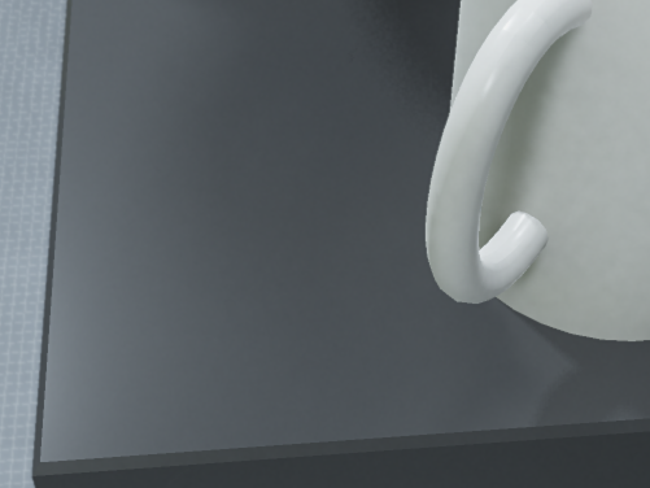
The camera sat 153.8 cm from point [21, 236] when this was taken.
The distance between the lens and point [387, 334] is 37.3 cm.
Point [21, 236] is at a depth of 153.8 cm.
